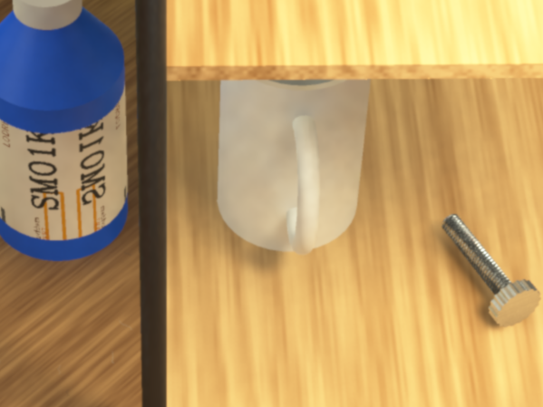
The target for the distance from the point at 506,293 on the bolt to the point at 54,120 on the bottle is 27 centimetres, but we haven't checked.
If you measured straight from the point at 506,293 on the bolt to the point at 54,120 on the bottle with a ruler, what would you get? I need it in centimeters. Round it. roughly 22 centimetres
